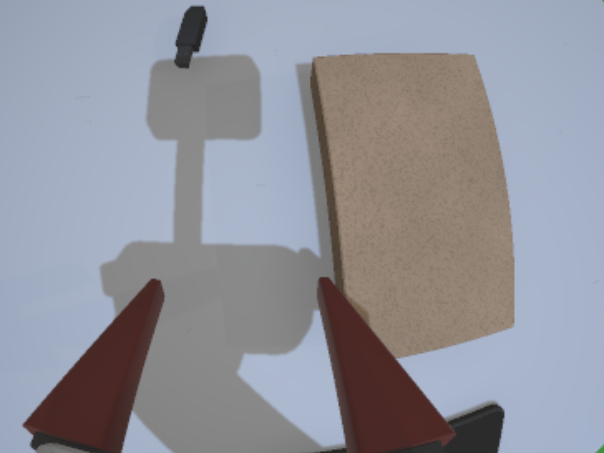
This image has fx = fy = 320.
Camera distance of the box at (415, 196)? 13.5 cm
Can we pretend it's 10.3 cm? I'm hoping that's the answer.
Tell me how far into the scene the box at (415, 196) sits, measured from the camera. 13.5 cm
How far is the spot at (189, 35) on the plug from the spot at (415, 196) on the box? 14.8 cm
